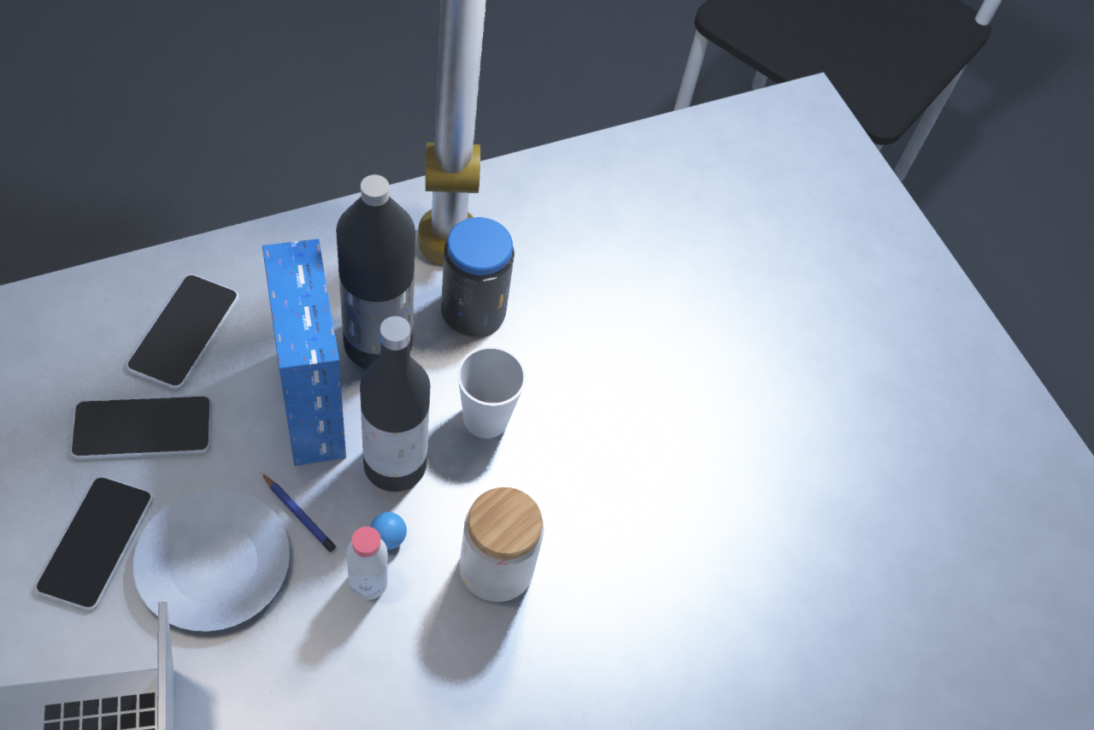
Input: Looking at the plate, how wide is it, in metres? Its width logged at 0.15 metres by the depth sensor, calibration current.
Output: 0.15 metres
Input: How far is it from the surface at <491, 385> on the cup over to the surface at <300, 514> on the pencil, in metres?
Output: About 0.25 metres
